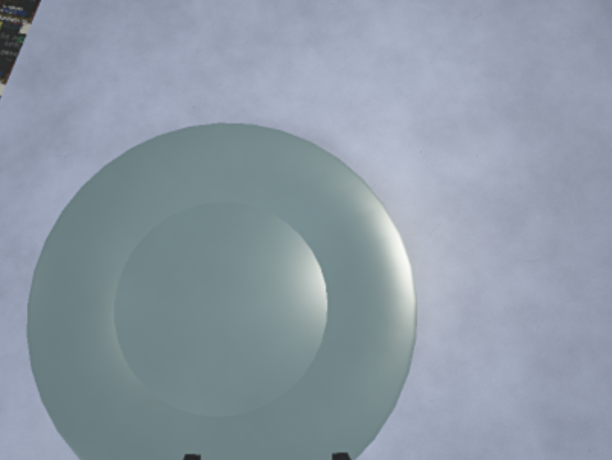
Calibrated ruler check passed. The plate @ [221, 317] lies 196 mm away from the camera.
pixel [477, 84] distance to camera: 253 mm
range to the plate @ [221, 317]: 196 mm
